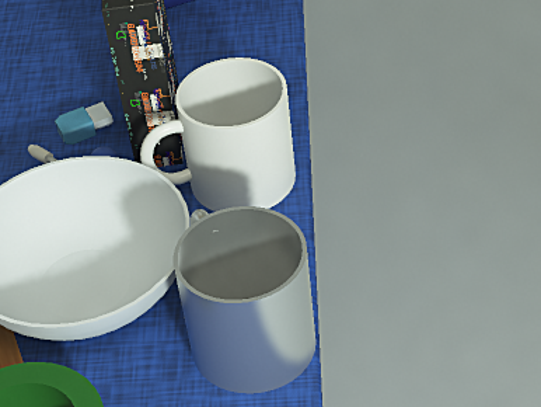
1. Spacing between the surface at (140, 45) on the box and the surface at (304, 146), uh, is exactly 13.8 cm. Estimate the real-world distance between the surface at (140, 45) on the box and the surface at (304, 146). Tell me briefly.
Straight line: 13.8 cm.
